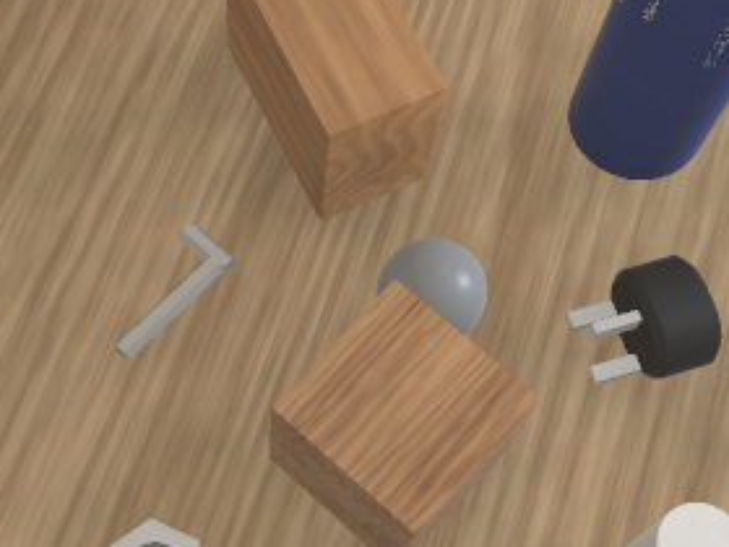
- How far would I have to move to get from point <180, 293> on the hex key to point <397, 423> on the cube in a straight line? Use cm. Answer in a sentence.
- The direct distance between point <180, 293> on the hex key and point <397, 423> on the cube works out to 11.3 centimeters.
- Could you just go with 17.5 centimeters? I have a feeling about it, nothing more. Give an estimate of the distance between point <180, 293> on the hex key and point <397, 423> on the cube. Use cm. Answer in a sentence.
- The segment joining point <180, 293> on the hex key and point <397, 423> on the cube has a length of 11.3 centimeters.
